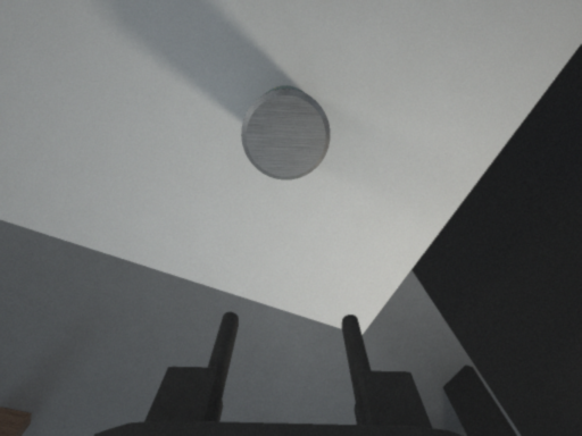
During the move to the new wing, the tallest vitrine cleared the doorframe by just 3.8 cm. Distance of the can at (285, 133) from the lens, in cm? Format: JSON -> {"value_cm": 20.7}
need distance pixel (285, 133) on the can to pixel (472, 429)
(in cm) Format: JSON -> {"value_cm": 184.9}
